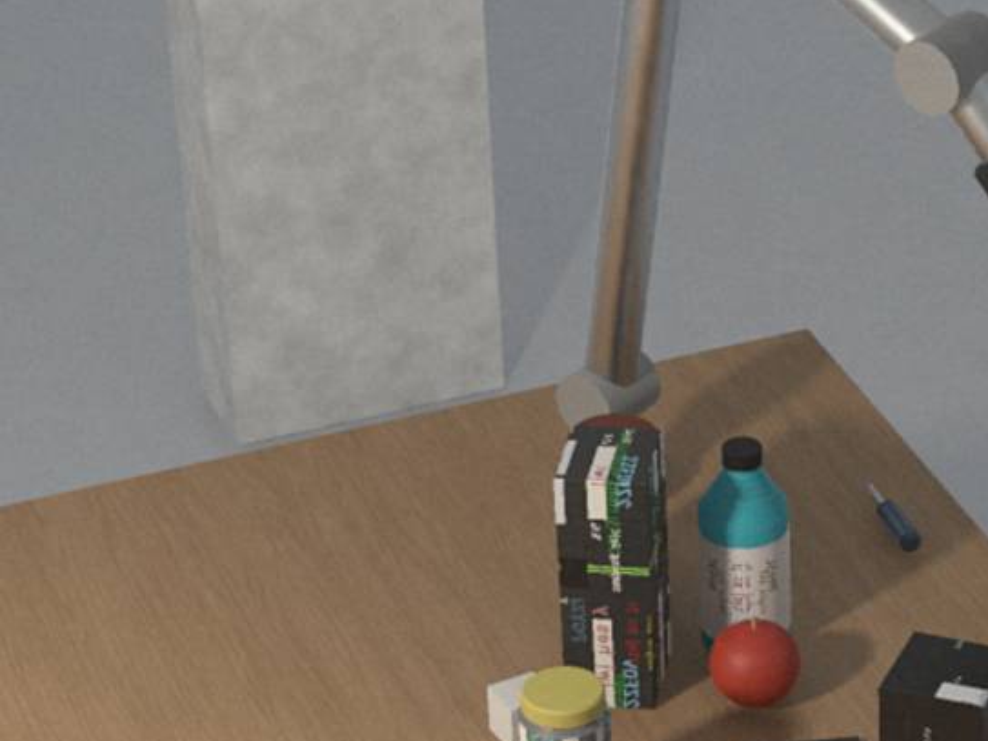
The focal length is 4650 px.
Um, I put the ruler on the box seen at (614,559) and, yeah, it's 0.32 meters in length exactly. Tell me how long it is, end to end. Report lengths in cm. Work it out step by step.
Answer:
Actual span = 32.0 cm, as given
There's nothing to calculate: the length is 32.0 cm.
